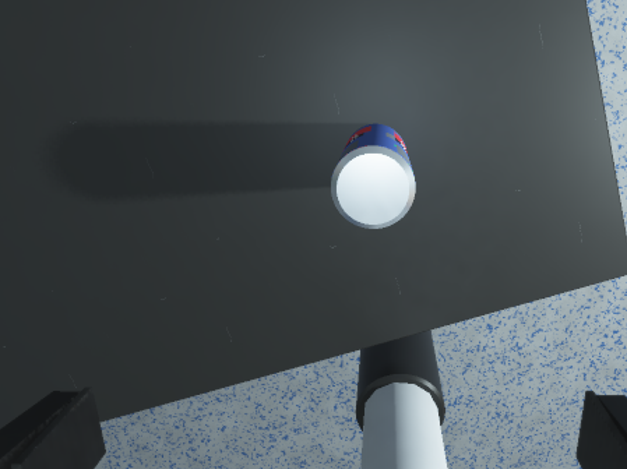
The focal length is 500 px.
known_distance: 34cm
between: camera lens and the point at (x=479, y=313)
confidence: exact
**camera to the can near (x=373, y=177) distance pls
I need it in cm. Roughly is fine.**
approximately 22cm

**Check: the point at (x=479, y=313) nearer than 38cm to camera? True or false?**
true

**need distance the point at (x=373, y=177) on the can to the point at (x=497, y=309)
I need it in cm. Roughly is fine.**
approximately 17cm

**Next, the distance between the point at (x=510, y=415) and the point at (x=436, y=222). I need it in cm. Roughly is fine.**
approximately 73cm

